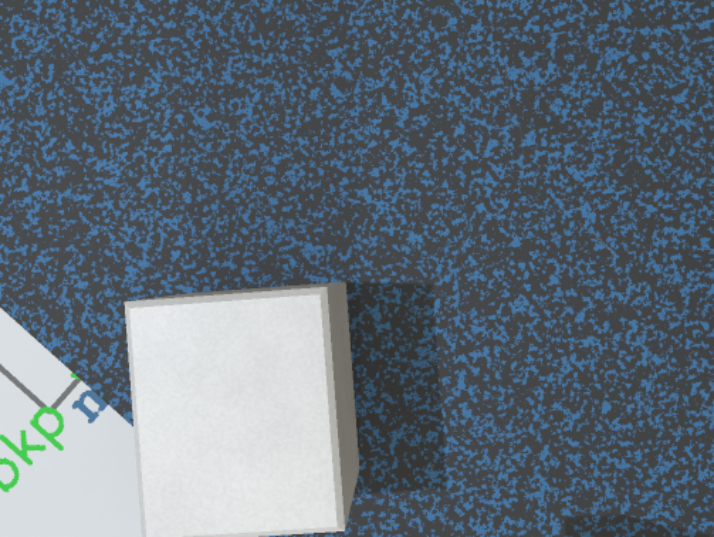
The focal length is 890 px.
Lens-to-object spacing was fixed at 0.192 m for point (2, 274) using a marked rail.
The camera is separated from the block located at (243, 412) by 0.143 m.
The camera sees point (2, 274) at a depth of 0.192 m.
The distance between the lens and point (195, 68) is 0.19 m.
